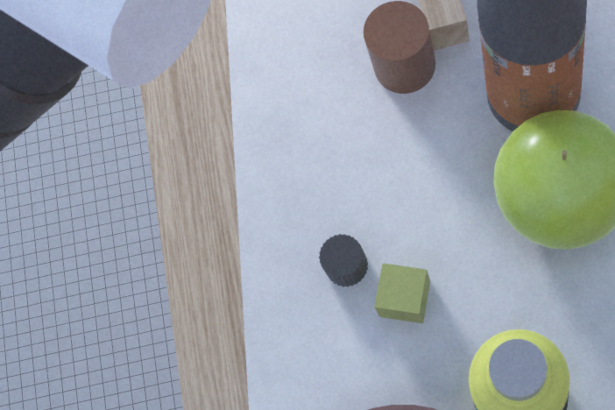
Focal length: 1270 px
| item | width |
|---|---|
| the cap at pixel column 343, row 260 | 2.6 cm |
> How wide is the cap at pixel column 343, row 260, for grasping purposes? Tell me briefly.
The cap at pixel column 343, row 260 measures 2.6 cm across.
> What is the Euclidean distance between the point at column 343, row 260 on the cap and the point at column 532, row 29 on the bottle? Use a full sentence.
Taking depth into account, the point at column 343, row 260 on the cap and the point at column 532, row 29 on the bottle are 19.3 cm apart.
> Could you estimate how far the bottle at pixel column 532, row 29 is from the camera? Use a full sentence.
The camera is separated from the bottle at pixel column 532, row 29 by 68.5 cm.
